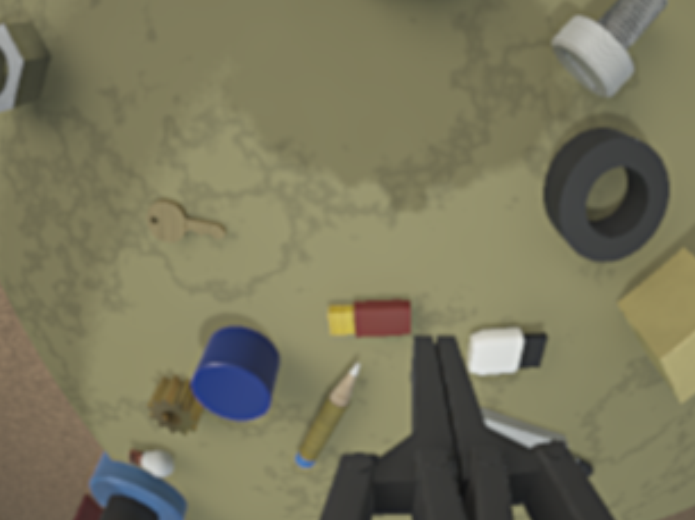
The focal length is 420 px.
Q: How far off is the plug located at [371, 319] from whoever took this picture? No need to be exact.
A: 19 centimetres.
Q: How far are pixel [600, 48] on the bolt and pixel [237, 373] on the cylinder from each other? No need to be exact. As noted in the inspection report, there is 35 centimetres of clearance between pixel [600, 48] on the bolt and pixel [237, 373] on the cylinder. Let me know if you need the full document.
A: 35 centimetres.
